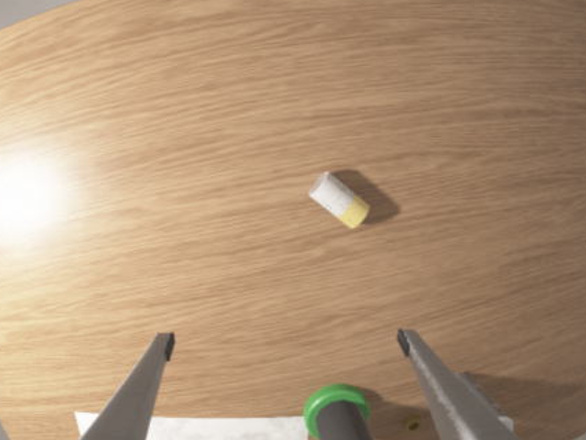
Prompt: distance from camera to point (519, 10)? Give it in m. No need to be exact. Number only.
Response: 0.46

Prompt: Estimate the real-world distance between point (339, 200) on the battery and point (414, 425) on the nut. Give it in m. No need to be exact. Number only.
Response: 0.37

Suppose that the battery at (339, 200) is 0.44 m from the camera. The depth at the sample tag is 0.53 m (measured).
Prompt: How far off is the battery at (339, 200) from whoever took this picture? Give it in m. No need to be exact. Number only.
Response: 0.44

